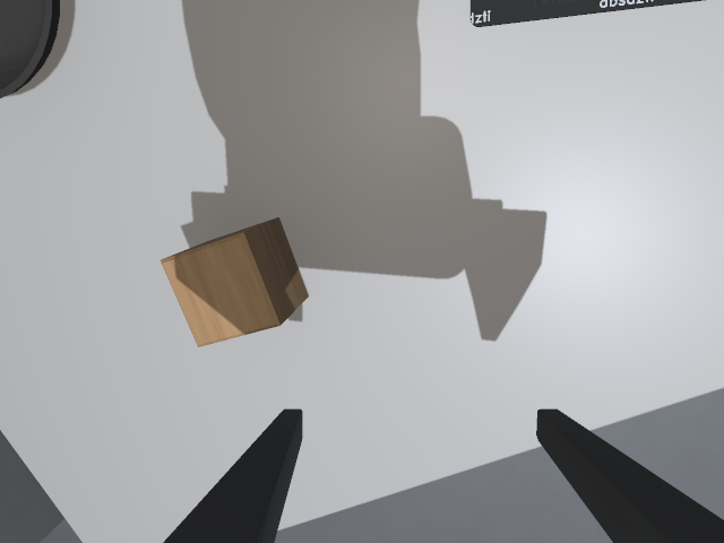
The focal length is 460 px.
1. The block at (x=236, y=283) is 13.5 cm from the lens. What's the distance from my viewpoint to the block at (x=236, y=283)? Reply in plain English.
The answer is 13.5 cm.
